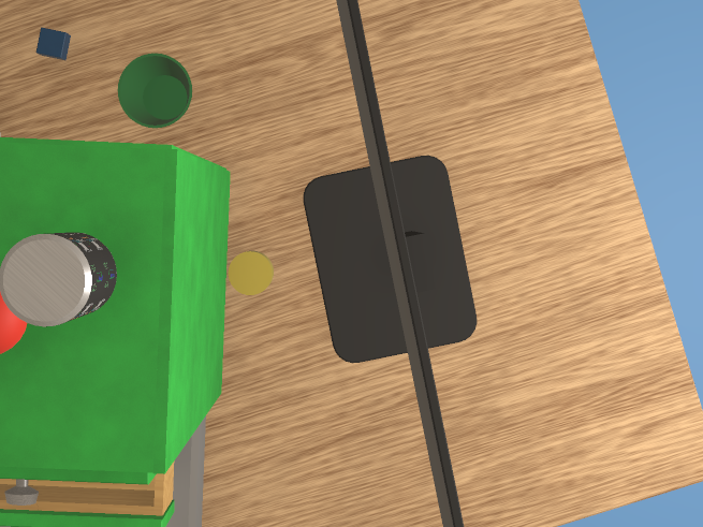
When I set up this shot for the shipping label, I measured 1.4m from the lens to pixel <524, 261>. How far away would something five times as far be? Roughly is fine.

7m

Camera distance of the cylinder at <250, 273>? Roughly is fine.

1.4m

